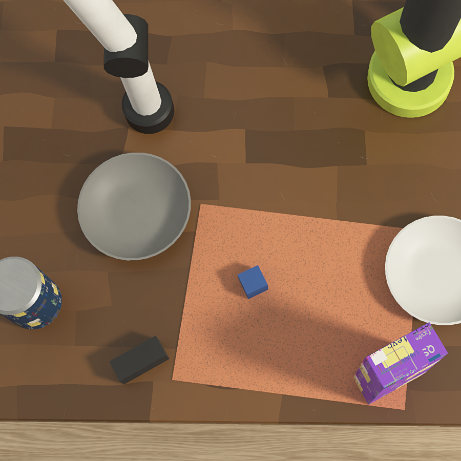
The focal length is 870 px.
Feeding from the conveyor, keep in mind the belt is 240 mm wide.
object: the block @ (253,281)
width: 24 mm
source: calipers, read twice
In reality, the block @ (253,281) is 24 mm wide.
